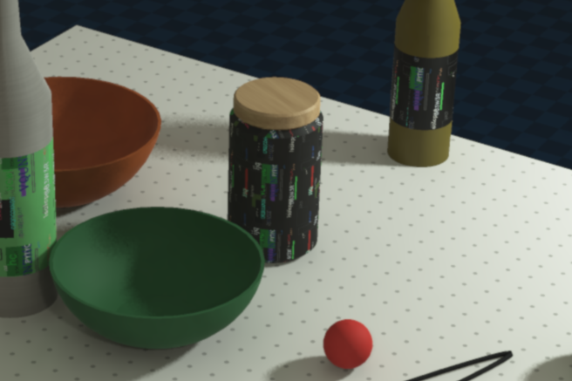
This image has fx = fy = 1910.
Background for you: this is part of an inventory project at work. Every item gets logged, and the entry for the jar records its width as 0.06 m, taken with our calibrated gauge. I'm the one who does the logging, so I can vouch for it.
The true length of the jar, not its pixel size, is 0.12 m.
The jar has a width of 0.06 m.
